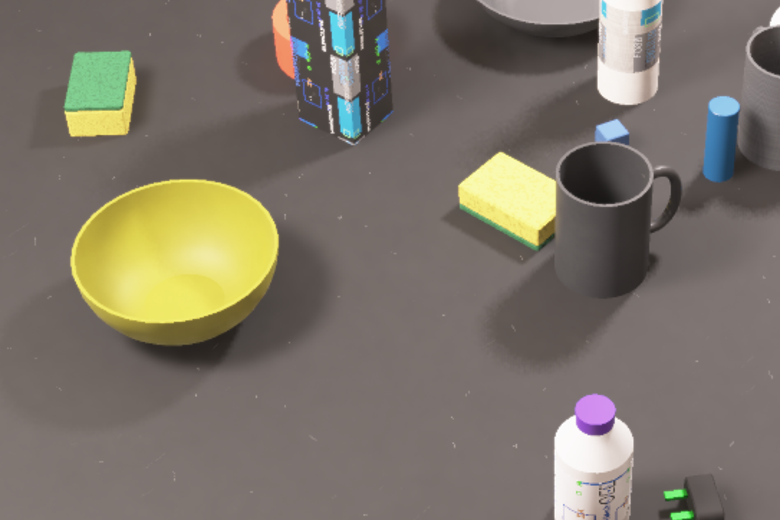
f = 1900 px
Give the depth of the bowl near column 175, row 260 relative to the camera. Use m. ~1.71 m
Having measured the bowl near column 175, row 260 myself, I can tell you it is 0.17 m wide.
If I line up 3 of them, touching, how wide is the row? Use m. 0.51 m
